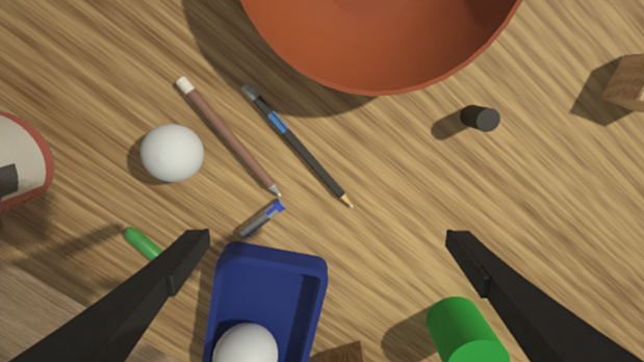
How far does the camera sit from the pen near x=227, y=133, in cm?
about 26.5 cm
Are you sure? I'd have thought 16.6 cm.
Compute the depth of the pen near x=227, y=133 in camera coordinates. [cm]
about 26.5 cm
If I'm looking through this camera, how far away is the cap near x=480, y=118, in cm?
about 24.2 cm
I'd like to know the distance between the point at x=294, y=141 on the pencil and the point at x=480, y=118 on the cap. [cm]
about 13.6 cm
